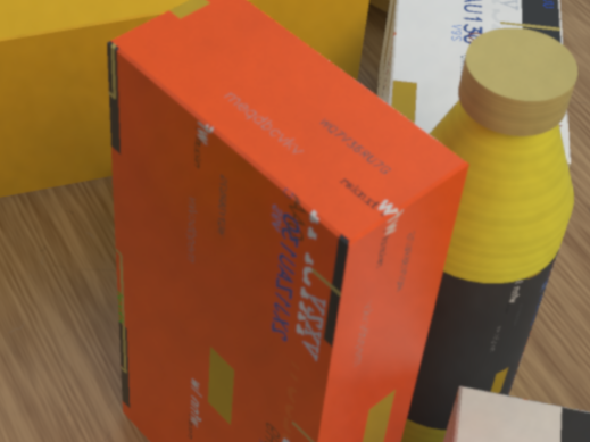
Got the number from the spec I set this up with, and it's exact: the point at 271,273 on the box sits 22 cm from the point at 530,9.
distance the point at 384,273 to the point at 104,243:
22 cm
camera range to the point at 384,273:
31 cm
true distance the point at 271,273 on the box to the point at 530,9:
22 cm
